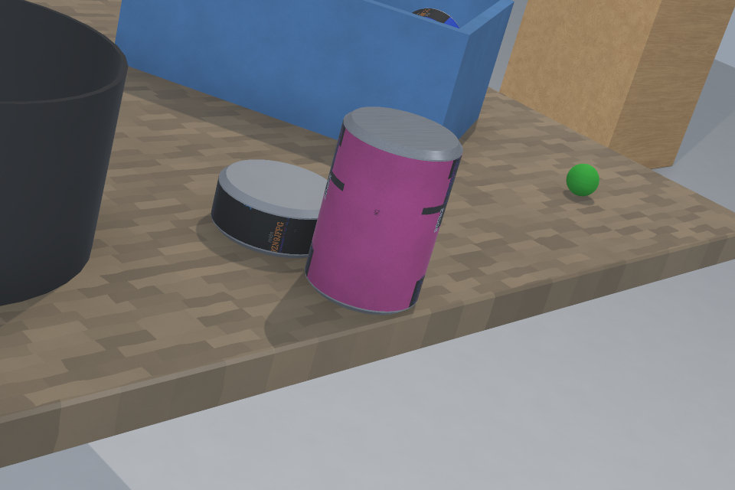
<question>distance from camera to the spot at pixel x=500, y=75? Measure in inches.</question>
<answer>168.4</answer>
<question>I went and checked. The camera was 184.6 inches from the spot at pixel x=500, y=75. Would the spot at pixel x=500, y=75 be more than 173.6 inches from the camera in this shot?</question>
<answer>Yes.</answer>
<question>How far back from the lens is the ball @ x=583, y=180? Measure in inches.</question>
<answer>41.7</answer>
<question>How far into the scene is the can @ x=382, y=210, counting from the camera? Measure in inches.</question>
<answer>28.2</answer>
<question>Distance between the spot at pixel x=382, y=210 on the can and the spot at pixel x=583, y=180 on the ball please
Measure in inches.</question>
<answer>15.6</answer>
